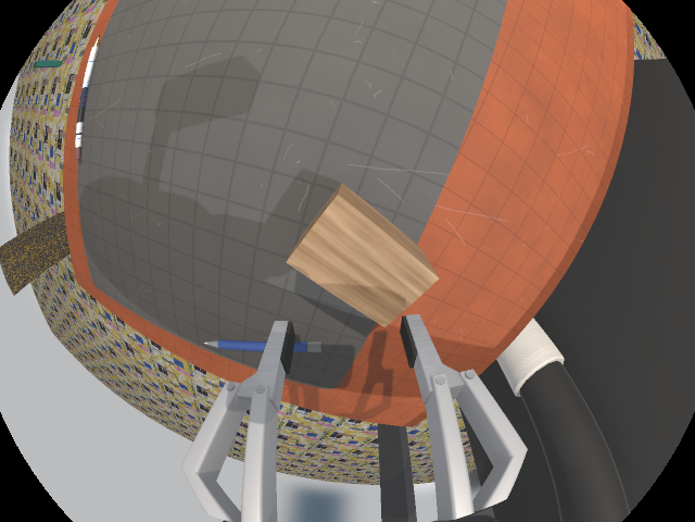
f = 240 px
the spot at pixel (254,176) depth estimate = 14.5 cm.
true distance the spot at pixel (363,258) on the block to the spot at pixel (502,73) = 16.7 cm.
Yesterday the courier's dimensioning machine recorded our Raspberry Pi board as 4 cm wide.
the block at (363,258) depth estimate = 12.1 cm.
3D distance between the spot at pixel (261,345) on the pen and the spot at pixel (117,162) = 23 cm.
